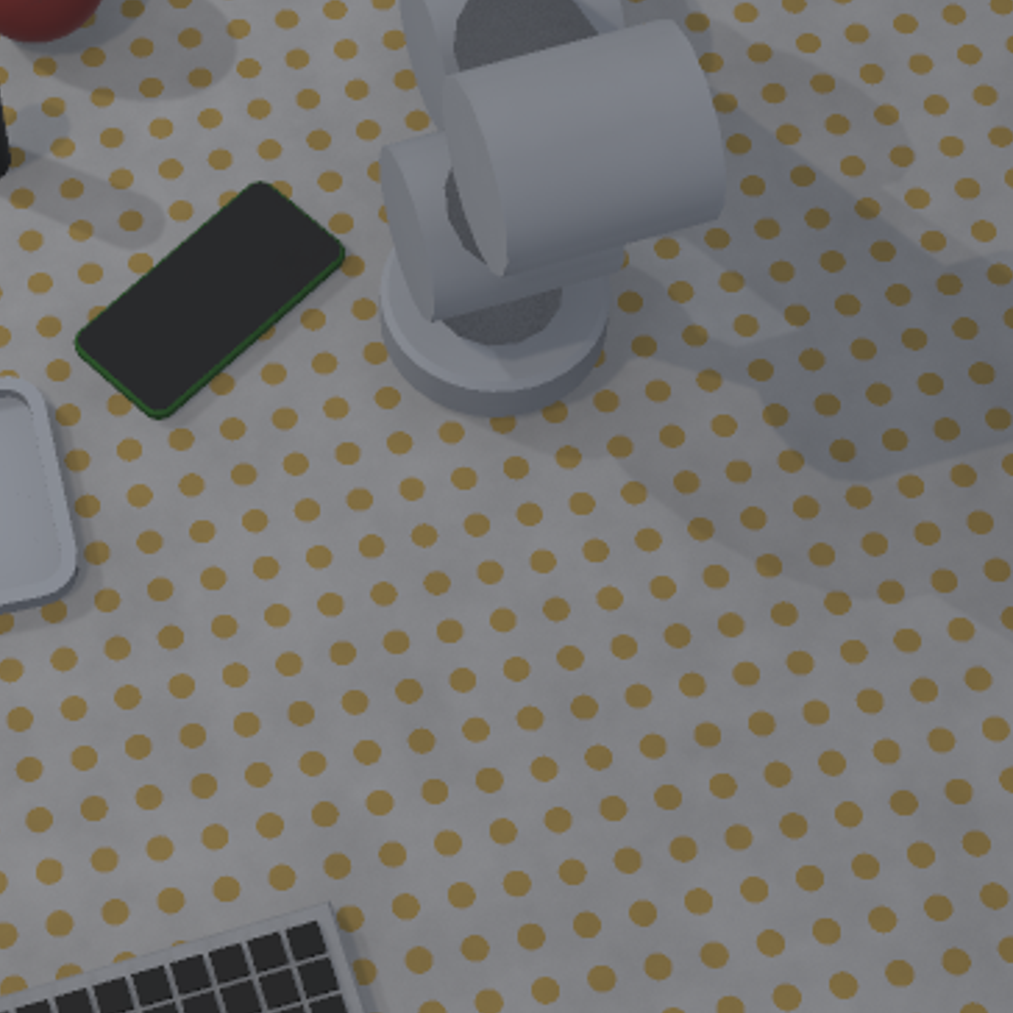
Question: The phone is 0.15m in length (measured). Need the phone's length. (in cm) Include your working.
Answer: Physical span ≈ 15.0 cm (as stated)
No estimate is needed, so the answer is 15.0 cm.
